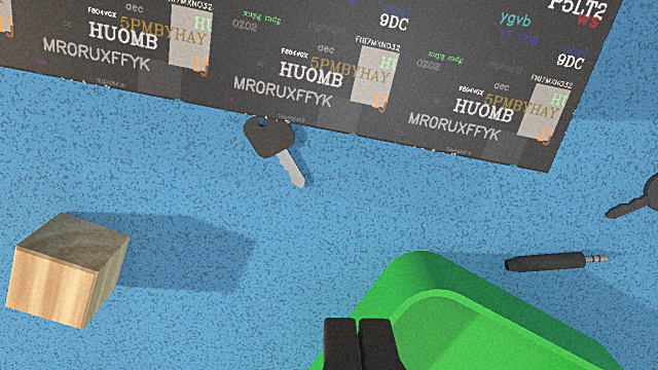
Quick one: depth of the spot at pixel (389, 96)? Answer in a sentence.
The spot at pixel (389, 96) is at a depth of 11.6 cm.
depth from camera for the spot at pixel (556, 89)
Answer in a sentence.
Relative to the camera, the spot at pixel (556, 89) sits at a depth of 11.6 cm.
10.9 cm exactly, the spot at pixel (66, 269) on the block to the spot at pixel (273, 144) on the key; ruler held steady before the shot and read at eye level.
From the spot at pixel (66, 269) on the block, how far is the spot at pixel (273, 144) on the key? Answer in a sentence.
In the real scene, the spot at pixel (66, 269) on the block and the spot at pixel (273, 144) on the key are separated by 10.9 cm, point to point.
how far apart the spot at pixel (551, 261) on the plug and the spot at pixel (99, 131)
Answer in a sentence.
The straight-line distance between the spot at pixel (551, 261) on the plug and the spot at pixel (99, 131) is 24.1 cm.
